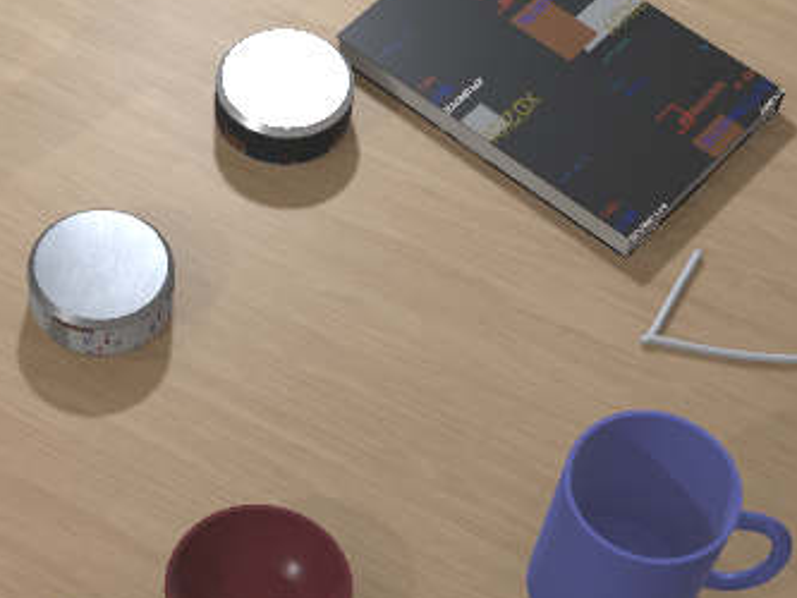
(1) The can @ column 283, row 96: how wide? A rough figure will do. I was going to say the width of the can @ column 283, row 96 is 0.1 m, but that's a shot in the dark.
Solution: about 0.08 m
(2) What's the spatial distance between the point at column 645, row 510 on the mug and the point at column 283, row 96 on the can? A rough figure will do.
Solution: about 0.34 m
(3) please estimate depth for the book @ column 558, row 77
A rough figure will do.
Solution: about 1.25 m
